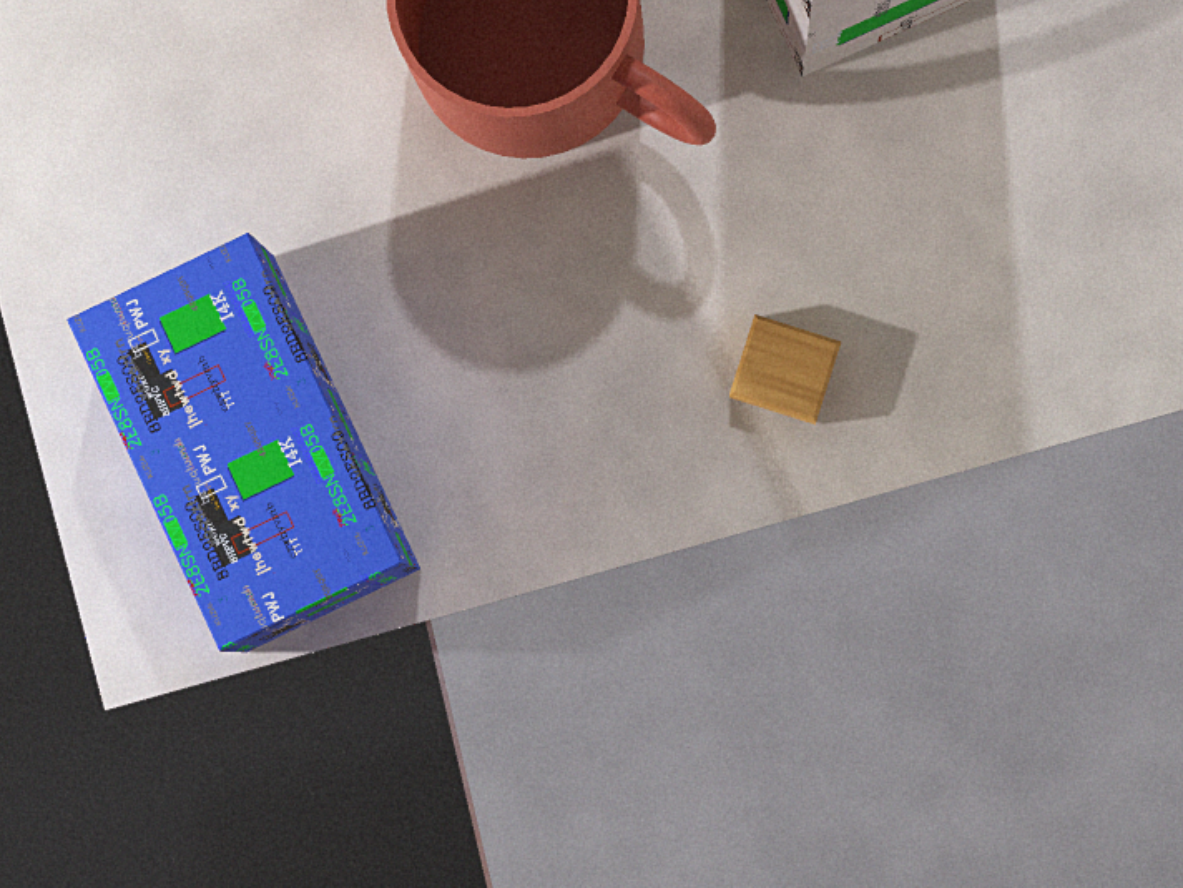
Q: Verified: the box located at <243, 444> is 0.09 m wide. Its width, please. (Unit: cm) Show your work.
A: True size ≈ 9.0 cm (as stated)
No estimate is needed, so the answer is 9.0 cm.
